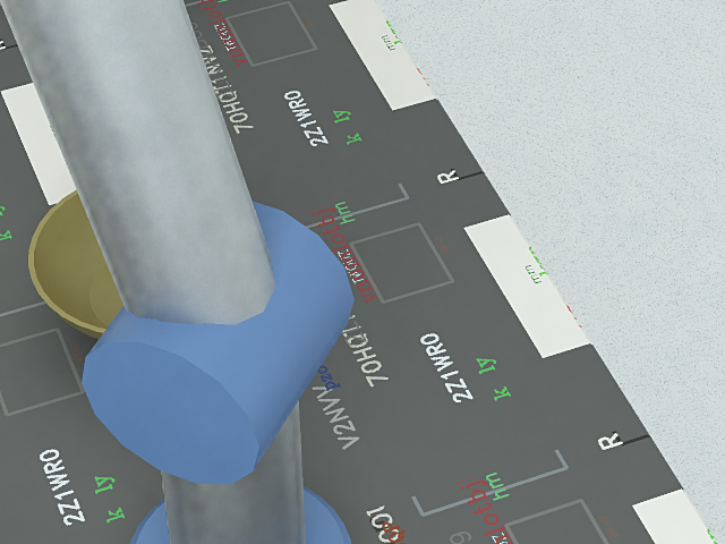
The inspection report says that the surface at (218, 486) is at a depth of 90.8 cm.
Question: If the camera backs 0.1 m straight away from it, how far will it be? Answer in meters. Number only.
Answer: 1.008

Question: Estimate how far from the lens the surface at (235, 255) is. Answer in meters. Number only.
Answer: 0.833

